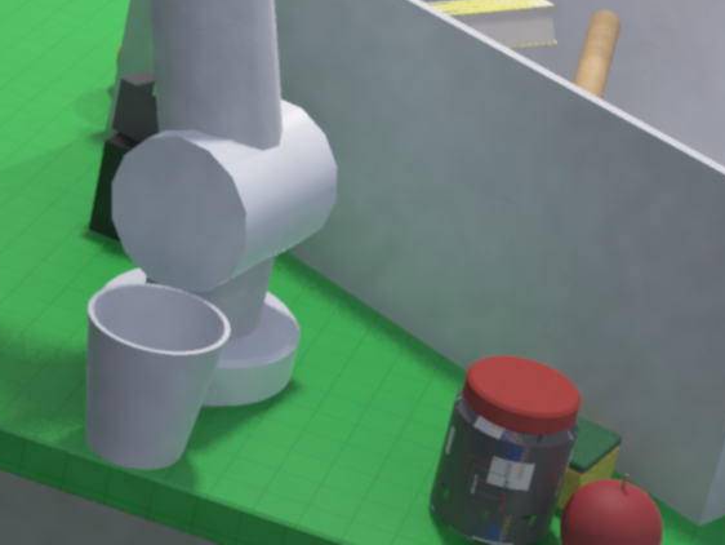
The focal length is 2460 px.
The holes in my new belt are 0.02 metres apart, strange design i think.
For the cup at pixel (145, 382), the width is 0.07 metres.
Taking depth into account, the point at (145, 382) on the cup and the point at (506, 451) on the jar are 0.21 metres apart.
